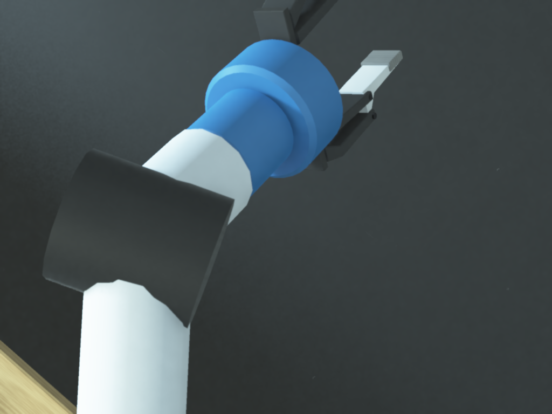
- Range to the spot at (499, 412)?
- about 63.7 inches
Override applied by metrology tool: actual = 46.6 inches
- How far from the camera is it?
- 46.6 inches
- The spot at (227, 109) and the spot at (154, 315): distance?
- about 4.1 inches
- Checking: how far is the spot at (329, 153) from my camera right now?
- about 21.7 inches
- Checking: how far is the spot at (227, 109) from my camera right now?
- about 19.2 inches
